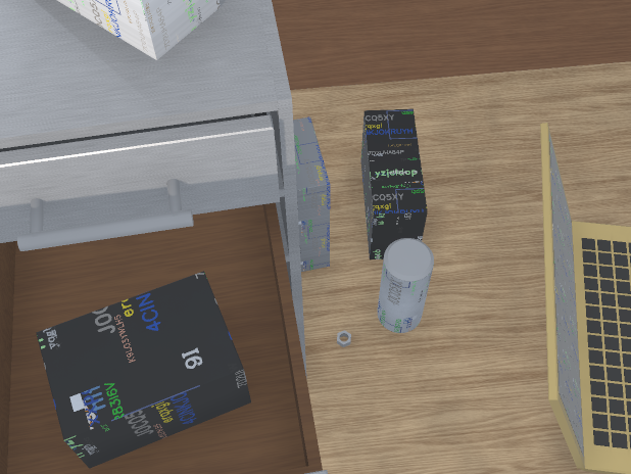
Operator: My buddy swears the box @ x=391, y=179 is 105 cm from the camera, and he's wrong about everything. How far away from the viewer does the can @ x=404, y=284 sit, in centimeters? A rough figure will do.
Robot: ~82 cm
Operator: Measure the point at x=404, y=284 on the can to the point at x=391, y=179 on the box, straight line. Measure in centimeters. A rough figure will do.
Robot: ~15 cm
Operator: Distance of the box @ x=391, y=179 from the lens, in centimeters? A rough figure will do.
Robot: ~91 cm
